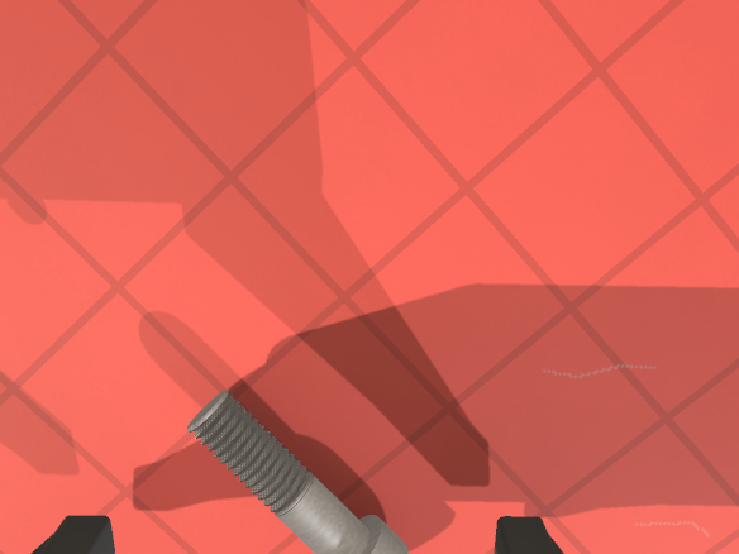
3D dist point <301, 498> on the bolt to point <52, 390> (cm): 5.3
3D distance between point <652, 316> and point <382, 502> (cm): 6.3
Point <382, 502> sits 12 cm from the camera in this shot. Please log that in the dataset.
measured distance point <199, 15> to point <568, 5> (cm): 6.4
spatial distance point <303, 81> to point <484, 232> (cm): 4.3
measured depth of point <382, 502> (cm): 12
